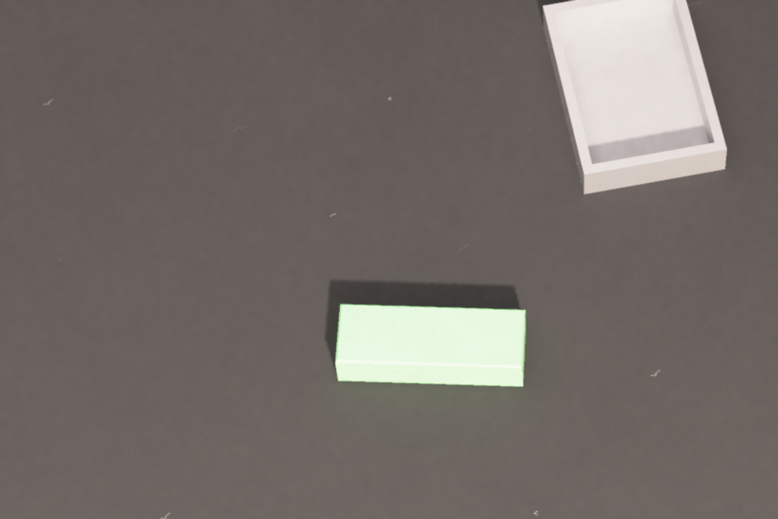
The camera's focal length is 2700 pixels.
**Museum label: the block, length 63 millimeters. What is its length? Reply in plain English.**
63 millimeters end to end.

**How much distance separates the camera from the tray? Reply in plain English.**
970 millimeters.

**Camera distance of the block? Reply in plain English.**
910 millimeters from the camera.

